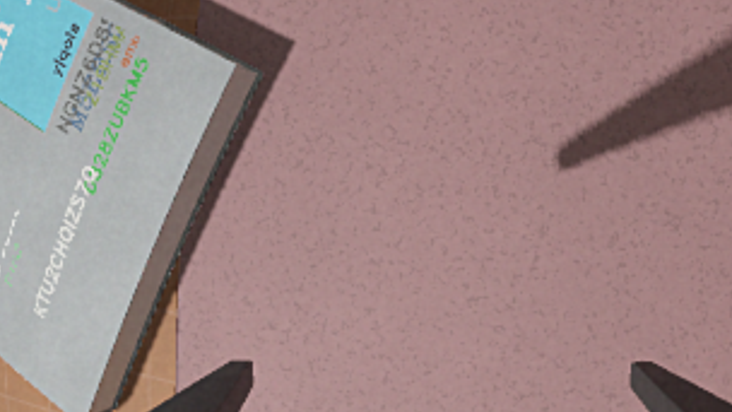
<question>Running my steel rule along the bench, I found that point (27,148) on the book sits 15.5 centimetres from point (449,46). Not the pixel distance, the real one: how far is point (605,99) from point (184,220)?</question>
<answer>Straight line: 14.5 centimetres.</answer>
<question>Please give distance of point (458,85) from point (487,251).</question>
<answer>Straight line: 5.2 centimetres.</answer>
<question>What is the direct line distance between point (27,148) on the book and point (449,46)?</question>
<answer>I get 15.5 centimetres.</answer>
